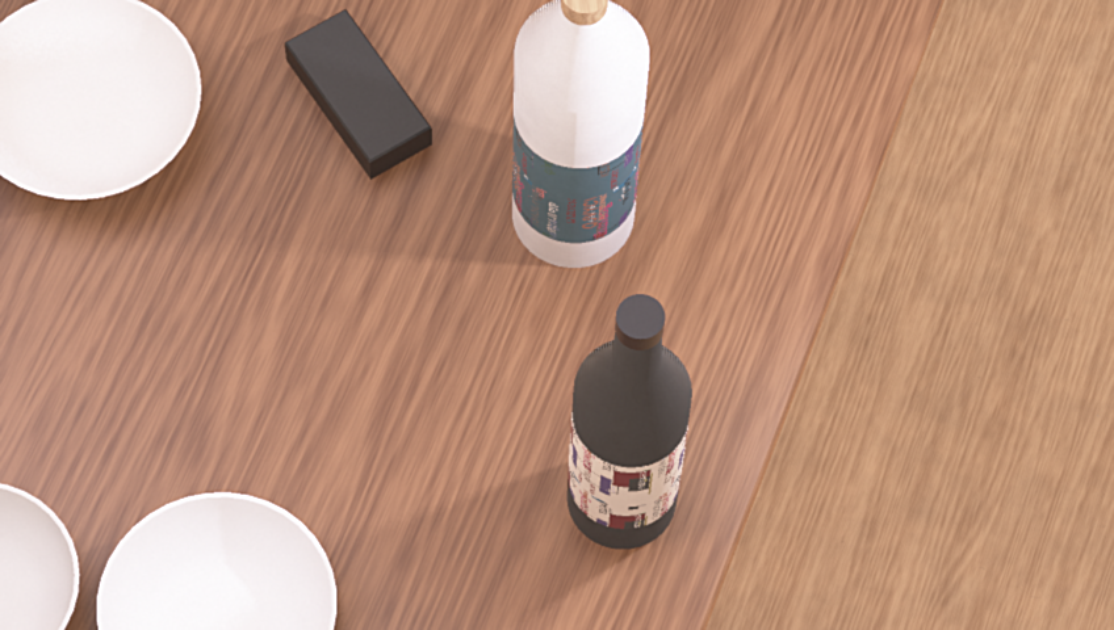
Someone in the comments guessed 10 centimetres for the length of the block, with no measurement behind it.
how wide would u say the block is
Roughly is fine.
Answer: 6 centimetres.
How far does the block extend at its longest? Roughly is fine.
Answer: 12 centimetres.
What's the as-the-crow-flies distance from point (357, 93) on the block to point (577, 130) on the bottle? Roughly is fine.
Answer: 27 centimetres.
